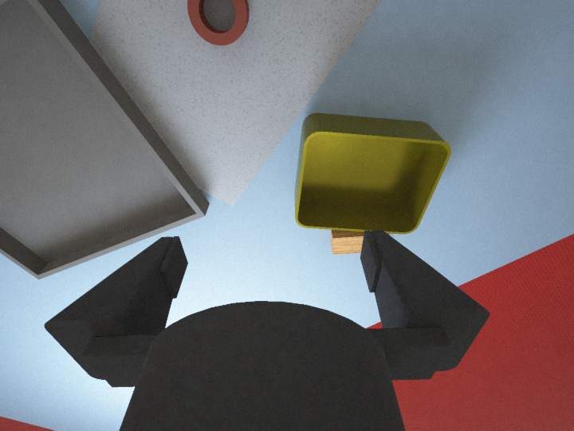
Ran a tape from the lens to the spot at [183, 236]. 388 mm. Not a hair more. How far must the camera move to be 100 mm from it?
288 mm
